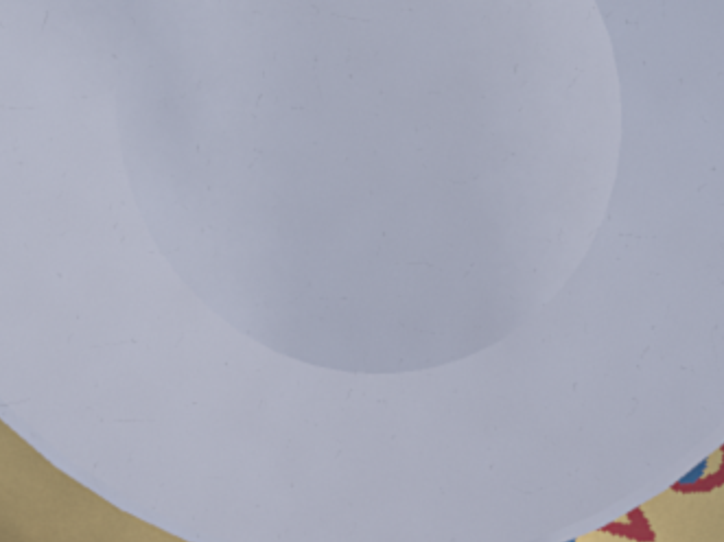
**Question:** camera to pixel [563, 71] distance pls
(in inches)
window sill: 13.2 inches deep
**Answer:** 4.8 inches.

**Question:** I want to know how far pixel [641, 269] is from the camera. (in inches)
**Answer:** 4.9 inches.

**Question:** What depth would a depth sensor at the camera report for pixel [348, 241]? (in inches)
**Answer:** 5.3 inches.

